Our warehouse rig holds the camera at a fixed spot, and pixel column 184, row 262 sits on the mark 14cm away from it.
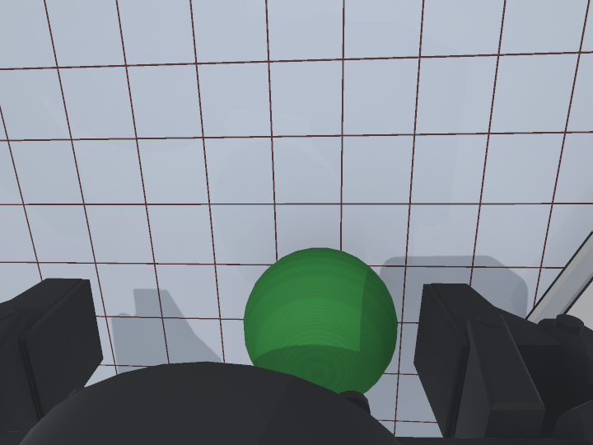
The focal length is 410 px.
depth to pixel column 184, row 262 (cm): 14
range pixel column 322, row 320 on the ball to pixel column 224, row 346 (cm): 7
